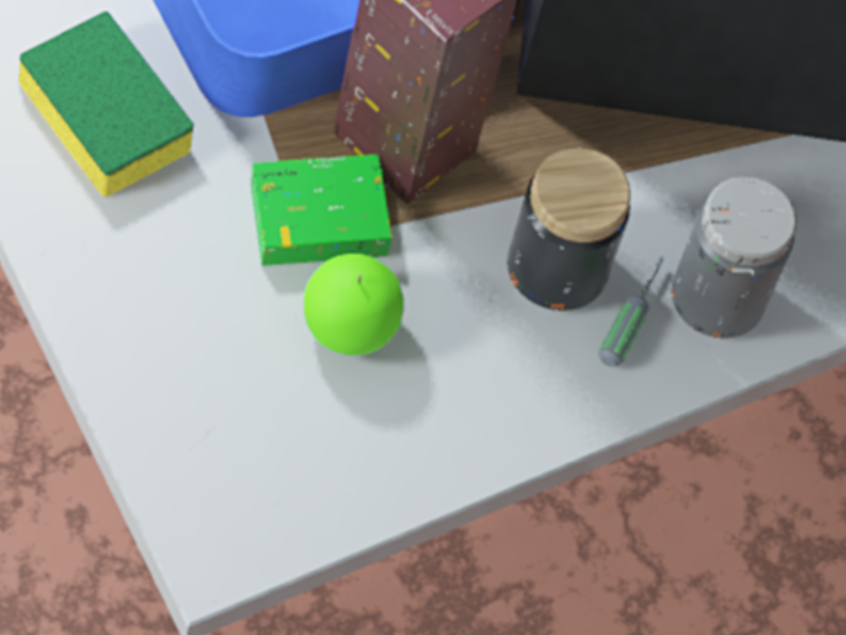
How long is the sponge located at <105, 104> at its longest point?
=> 0.12 m.
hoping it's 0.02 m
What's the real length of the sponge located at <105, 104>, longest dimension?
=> 0.12 m.
